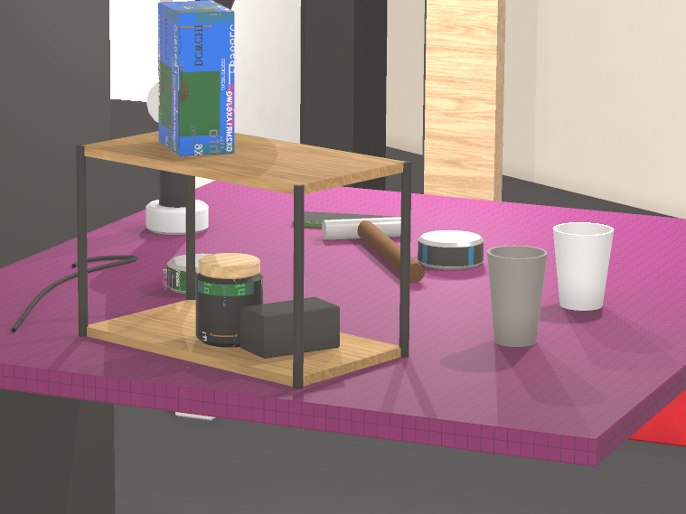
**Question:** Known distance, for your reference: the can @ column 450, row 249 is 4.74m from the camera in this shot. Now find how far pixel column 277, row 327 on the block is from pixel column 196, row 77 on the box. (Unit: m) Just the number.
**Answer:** 0.39

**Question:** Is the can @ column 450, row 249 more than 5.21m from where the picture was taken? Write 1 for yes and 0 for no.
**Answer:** 0

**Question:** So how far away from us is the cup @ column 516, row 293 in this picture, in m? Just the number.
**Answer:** 4.23

